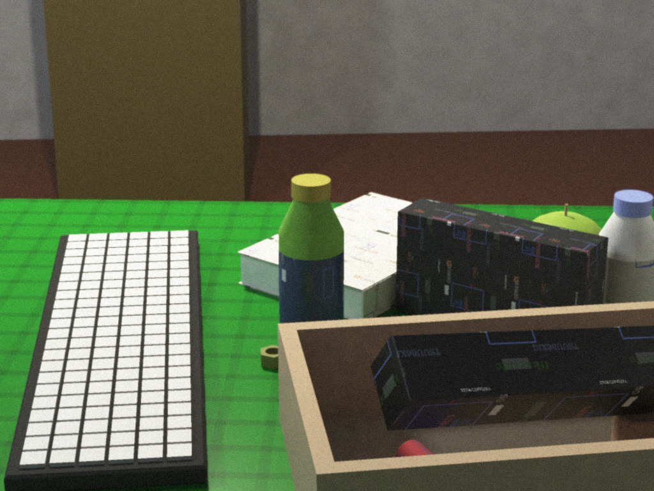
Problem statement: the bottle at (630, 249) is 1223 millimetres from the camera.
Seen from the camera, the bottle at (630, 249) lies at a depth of 1223 millimetres.
